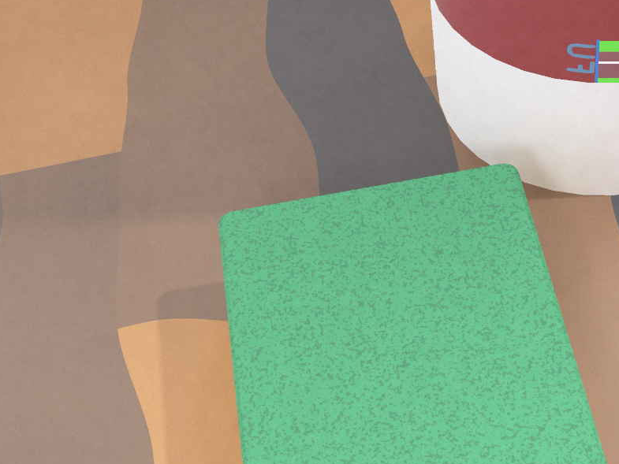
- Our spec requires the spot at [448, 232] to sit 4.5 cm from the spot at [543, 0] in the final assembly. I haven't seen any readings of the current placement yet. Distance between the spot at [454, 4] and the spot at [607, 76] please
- approx. 4.1 cm
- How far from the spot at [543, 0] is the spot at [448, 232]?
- approx. 5.6 cm
